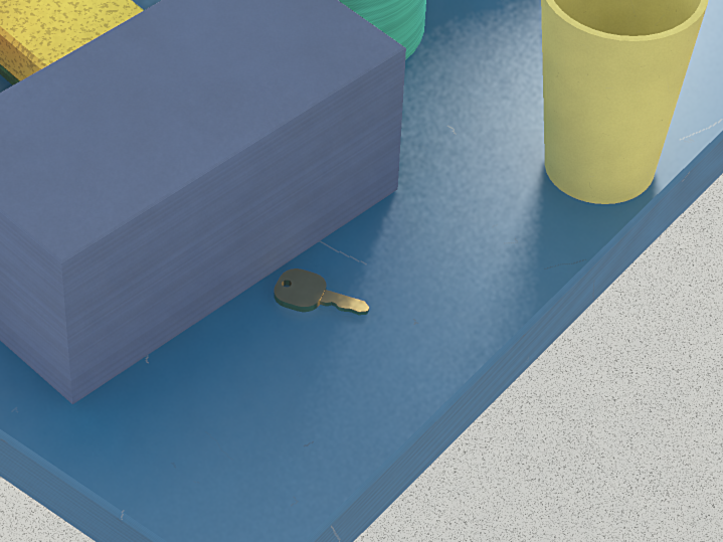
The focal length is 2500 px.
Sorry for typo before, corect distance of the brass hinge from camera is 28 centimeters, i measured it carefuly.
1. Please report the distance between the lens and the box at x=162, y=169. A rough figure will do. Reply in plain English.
Roughly 95 centimeters.
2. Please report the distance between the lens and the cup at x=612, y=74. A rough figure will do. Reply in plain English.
Estimated at 100 centimeters.
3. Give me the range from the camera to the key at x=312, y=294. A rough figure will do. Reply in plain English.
Approximately 101 centimeters.
